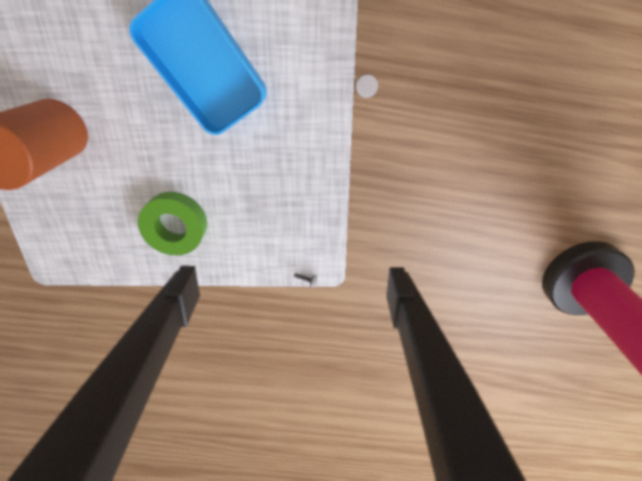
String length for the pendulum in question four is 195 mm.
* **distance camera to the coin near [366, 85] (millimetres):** 352
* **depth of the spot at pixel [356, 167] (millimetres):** 391
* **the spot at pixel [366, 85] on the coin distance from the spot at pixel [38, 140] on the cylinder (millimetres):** 269
